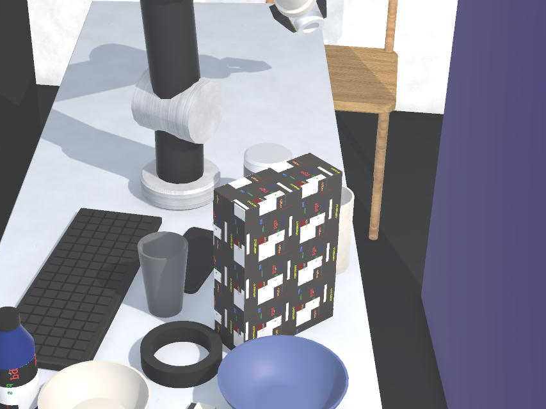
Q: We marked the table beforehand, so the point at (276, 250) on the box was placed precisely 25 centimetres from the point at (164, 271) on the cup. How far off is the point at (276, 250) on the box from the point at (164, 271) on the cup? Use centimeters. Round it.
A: Based on your figure, 25 centimetres.
